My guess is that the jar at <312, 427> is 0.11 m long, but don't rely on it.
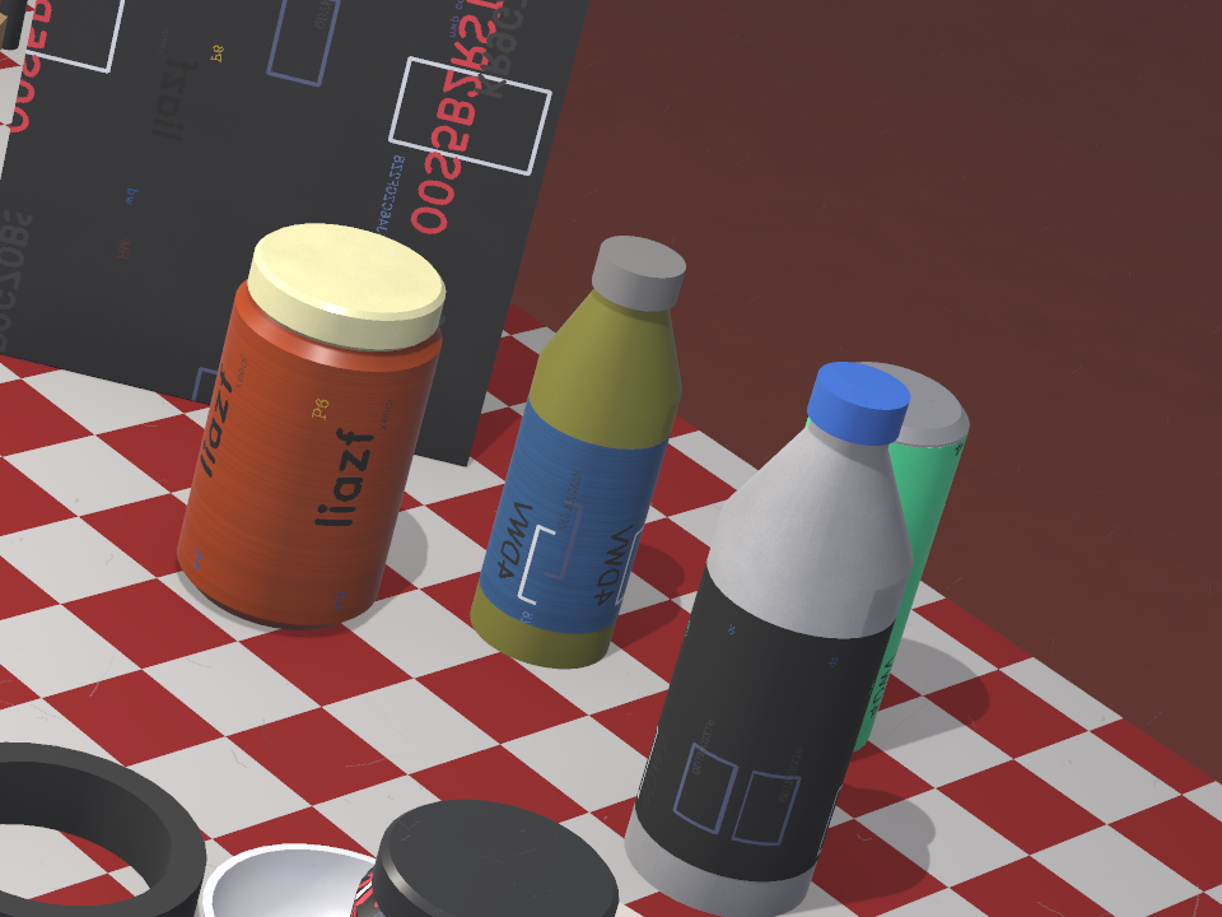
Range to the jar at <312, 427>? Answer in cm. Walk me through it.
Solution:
True size ≈ 14.0 cm
Edges: (262, 625), (361, 229)
Apparent size = sqrt((361 - 262)^2 + (625 - 229)^2) = 408 px
Focal length ≈ 4440 px
Distance from the camera = focal length * true size / apparent size = 4440 * 14.0 / 408 = 152.4 cm
